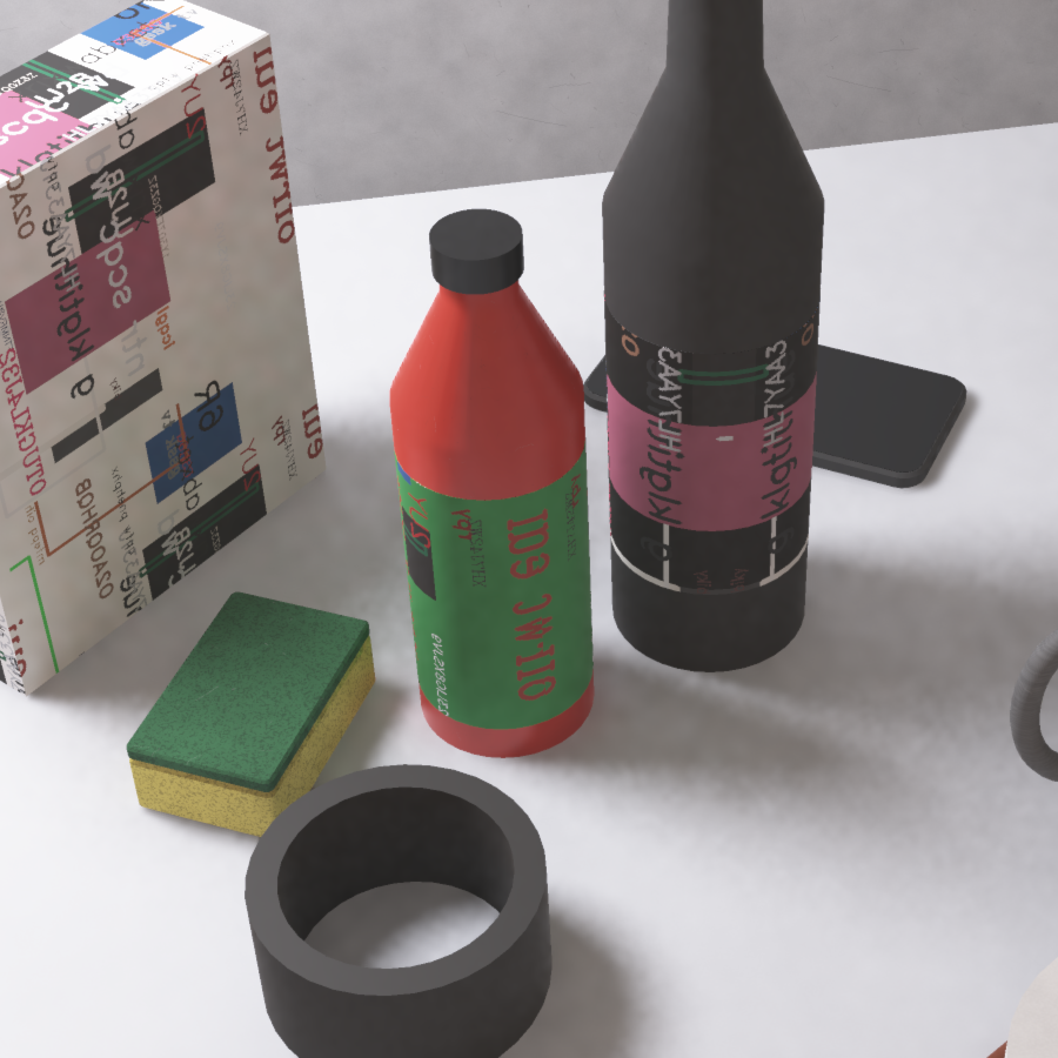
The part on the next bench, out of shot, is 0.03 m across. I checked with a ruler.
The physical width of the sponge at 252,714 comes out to 0.06 m.
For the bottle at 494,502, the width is 0.06 m.
